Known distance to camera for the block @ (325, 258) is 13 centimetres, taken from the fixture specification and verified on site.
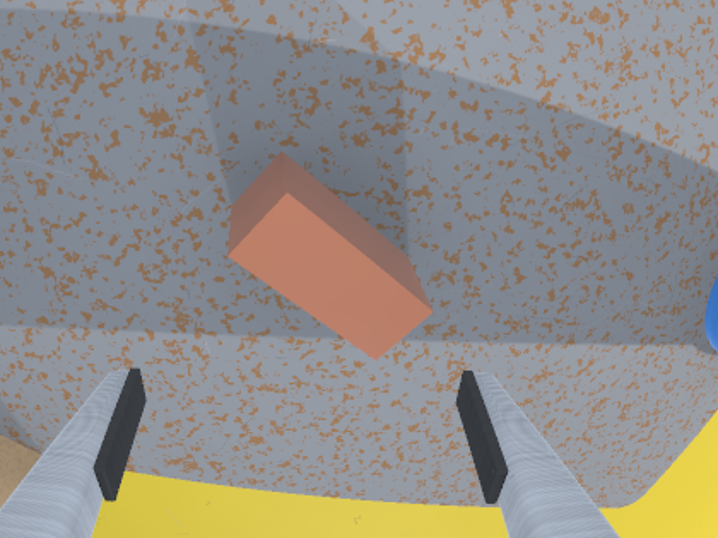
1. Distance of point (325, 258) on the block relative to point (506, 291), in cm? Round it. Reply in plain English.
It comes to 8 centimetres.
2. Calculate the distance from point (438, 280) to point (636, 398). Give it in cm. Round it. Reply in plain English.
It comes to 12 centimetres.
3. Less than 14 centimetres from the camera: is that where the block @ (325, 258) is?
yes
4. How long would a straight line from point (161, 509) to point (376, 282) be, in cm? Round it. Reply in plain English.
It comes to 15 centimetres.
